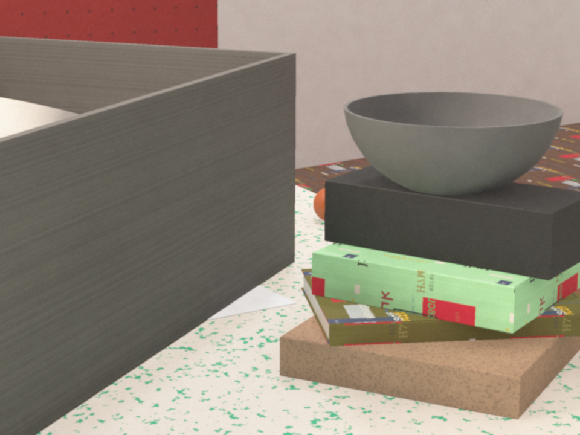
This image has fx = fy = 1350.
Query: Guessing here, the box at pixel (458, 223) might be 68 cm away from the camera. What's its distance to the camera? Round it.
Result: About 108 cm
